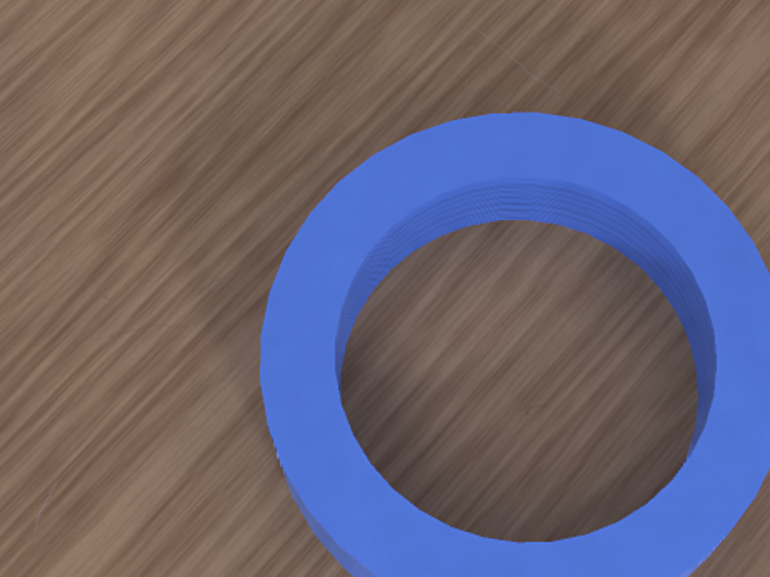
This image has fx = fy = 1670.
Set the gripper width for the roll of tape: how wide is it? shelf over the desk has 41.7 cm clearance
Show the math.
Depth ≈ 33.0 cm
Opposite edges: (334, 186), (706, 558)
Size in pixels = √((706 - 334)² + (558 - 186)²) = 526 px
Physical size = depth × size in pixels / focal length = 33.0 × 526 / 1670 = 10.4 cm
